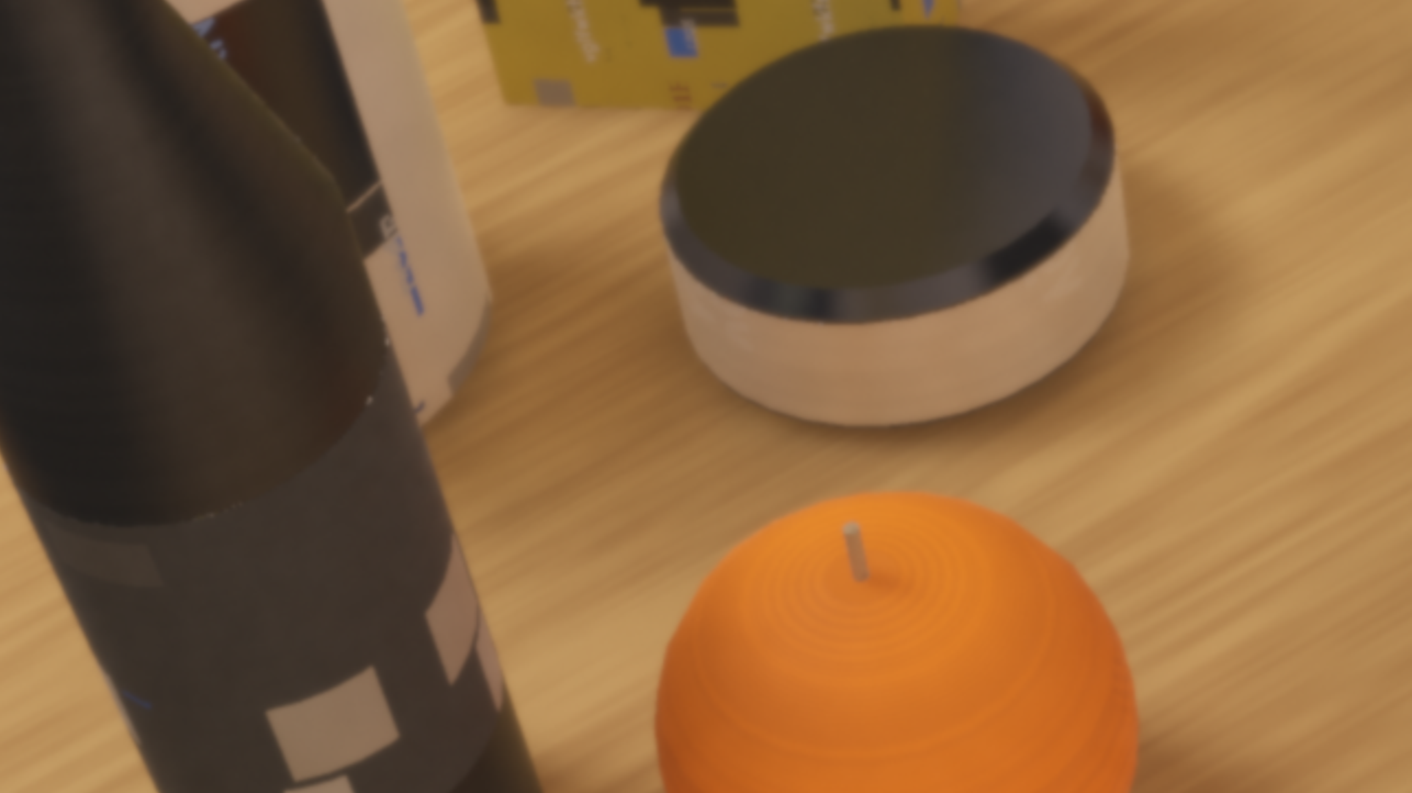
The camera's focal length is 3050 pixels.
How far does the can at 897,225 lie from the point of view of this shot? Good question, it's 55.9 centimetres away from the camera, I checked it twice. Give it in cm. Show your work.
Depth = 55.9 cm, as given
Answer: 55.9 cm
